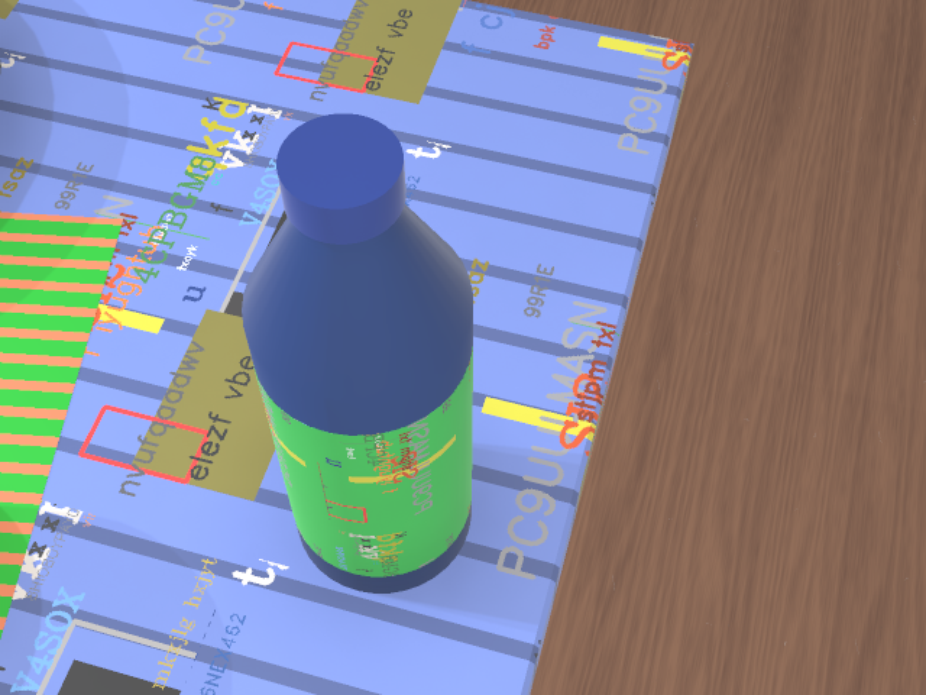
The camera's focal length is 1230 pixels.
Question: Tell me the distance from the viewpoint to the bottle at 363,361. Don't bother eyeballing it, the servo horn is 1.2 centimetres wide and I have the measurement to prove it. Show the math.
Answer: Real size ≈ 6.0 cm
Edges: (251, 353), (472, 353)
Size in pixels = 472 − 251 = 221 px
Distance from the camera = focal length × real size ÷ size in pixels = 1230 × 6.0 ÷ 221 = 33.4 cm
